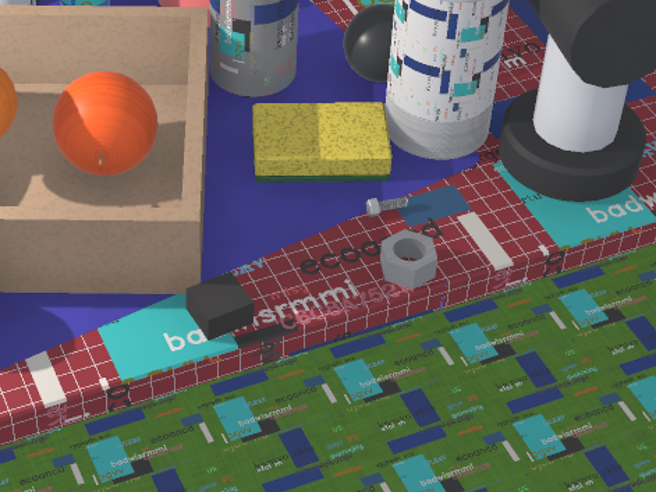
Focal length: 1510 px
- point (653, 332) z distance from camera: 1.979 m
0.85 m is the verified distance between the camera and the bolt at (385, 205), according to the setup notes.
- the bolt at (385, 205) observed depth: 0.85 m
